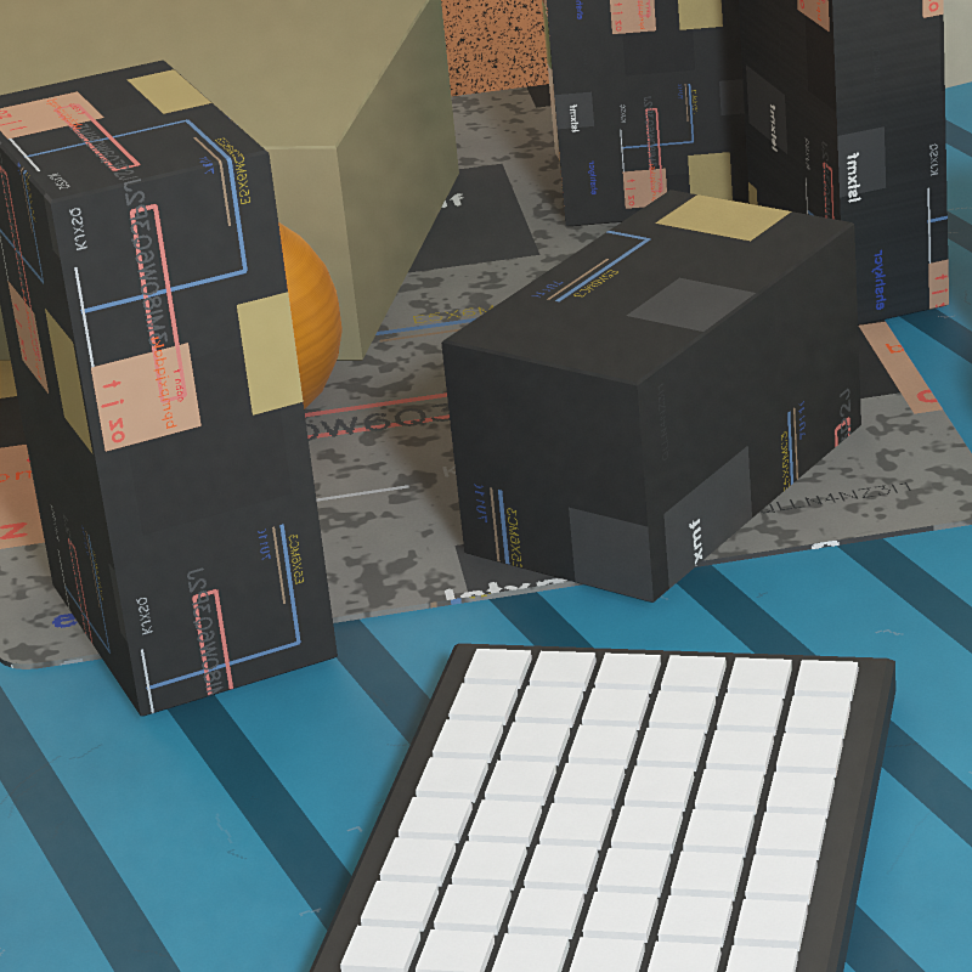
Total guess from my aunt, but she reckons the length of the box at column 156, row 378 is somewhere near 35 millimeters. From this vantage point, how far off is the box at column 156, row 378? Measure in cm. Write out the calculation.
True span ~ 18.5 cm
Opposite edges: (105, 73), (221, 691)
Span in pixels = sqrt((221 - 105)**2 + (691 - 73)**2) = 629 px
Focal length ~ 2890 px
Depth = focal length * true span / span in pixels = 2890 * 18.5 / 629 = 85.0 cm
